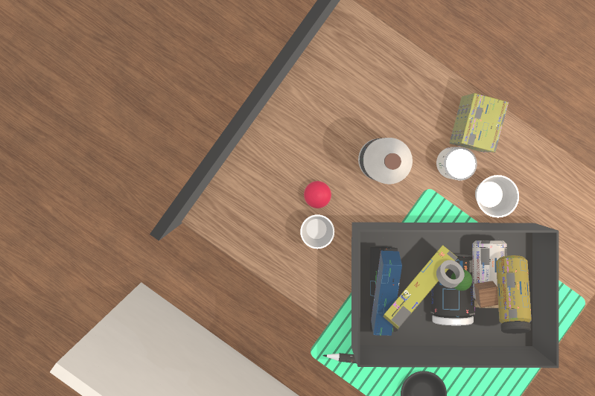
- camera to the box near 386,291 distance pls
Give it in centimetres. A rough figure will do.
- 230 centimetres
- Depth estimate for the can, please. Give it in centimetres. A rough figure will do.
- 234 centimetres
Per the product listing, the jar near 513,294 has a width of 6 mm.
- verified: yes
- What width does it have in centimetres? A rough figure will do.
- Roughly 6 centimetres. The 6 mm figure must have the wrong number or unit.
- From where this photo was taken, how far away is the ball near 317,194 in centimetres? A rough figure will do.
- 240 centimetres
